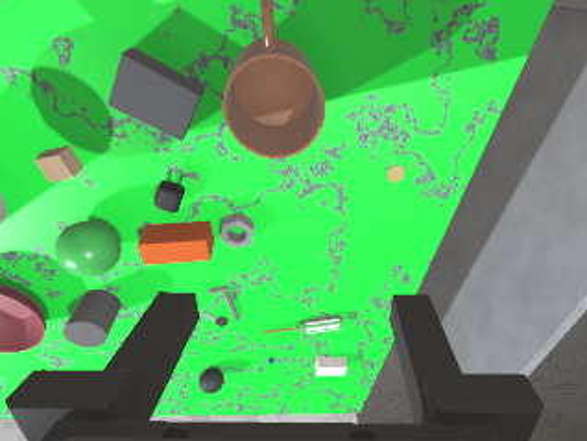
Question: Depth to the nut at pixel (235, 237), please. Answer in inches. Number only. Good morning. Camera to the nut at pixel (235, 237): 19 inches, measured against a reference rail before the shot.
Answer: 19

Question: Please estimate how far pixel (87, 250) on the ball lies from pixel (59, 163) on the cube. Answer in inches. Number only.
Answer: 3.7

